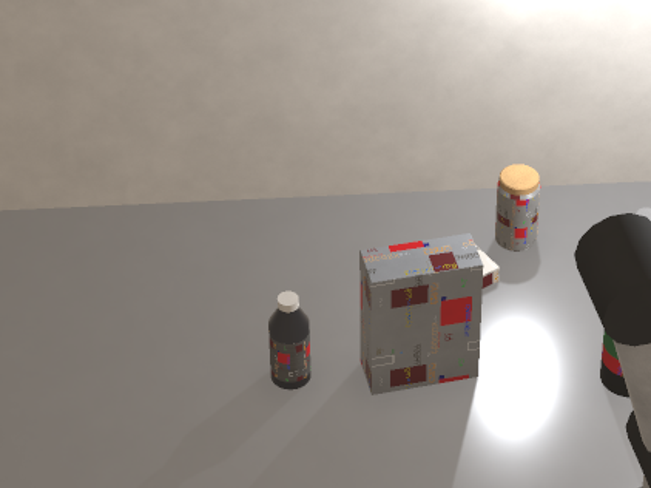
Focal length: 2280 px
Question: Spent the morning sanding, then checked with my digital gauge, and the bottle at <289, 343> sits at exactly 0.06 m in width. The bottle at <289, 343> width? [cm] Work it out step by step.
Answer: Real size ≈ 6.0 cm (as stated)
No estimate is needed, so the answer is 6.0 cm.
